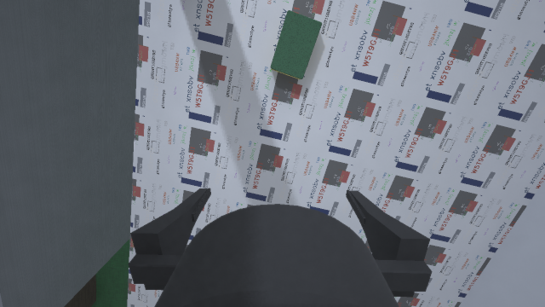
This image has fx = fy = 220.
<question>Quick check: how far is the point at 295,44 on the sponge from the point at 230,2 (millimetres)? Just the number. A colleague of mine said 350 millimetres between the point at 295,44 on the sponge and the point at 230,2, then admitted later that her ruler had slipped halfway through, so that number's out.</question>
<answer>147</answer>
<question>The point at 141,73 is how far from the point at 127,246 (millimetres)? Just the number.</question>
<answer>1408</answer>
